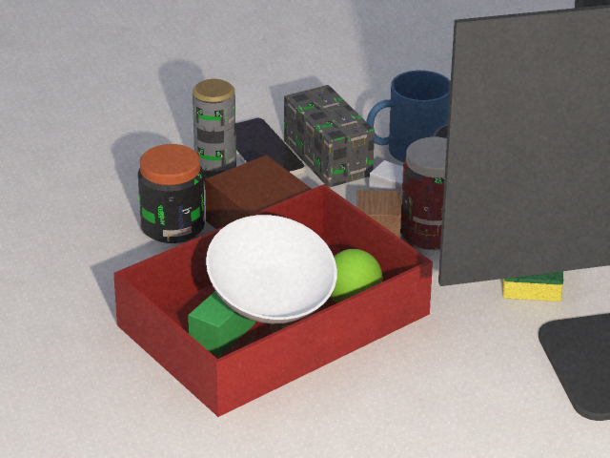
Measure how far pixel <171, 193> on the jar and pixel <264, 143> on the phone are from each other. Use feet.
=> 0.8
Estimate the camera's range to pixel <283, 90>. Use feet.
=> 8.2
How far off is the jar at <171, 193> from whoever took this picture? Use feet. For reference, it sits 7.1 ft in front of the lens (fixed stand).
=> 7.1
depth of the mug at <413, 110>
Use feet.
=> 7.6
